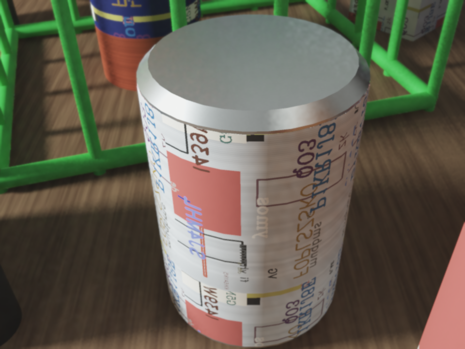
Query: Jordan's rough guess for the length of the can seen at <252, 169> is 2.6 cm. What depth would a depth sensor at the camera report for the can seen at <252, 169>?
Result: 14.3 cm
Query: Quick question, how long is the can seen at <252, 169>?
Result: 12.5 cm
